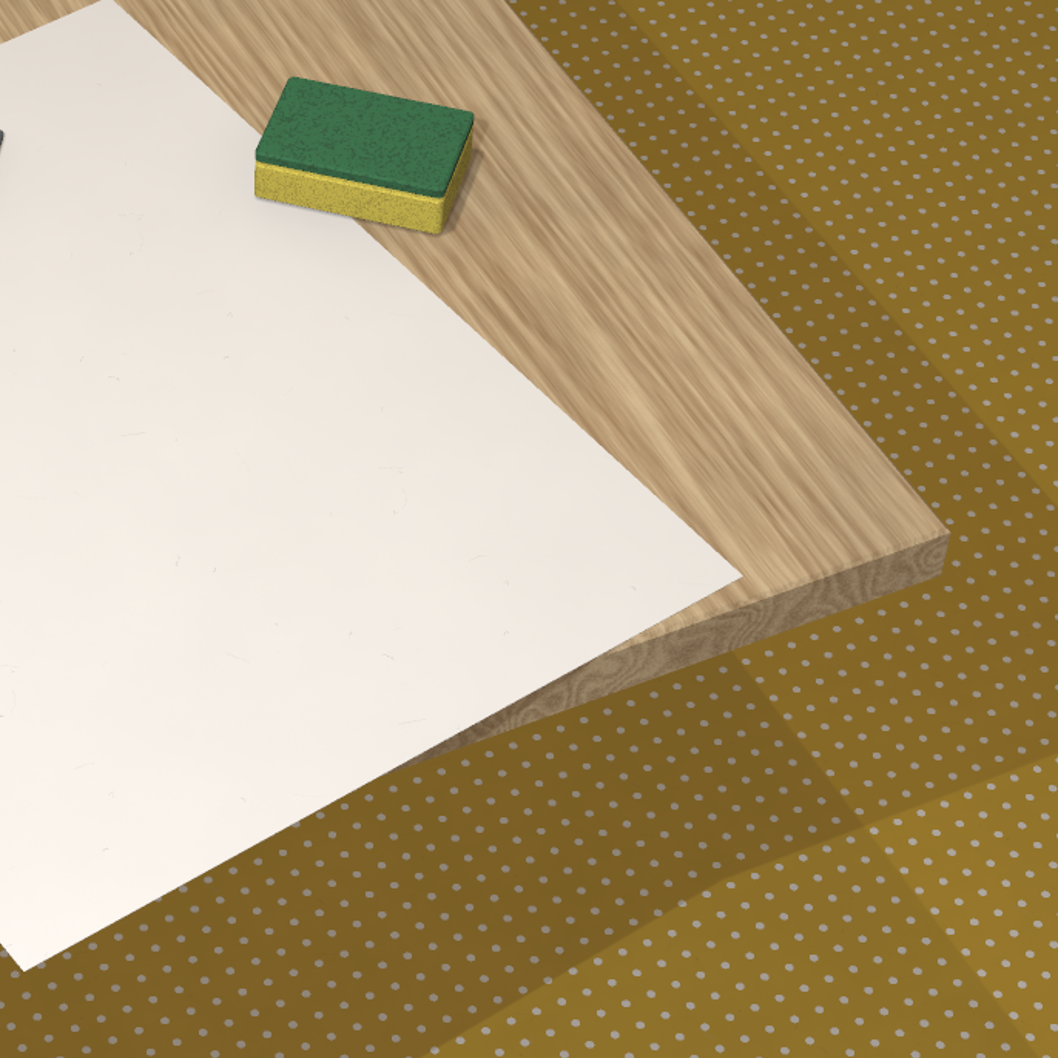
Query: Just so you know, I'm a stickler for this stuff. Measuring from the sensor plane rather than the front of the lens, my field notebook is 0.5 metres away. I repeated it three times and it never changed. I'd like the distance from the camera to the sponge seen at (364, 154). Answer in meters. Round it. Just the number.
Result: 1.5
